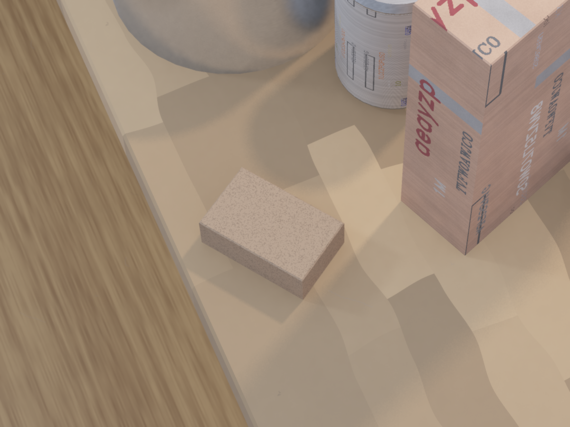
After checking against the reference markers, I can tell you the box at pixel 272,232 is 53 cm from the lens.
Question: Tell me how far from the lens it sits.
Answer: You said it's 53 cm.

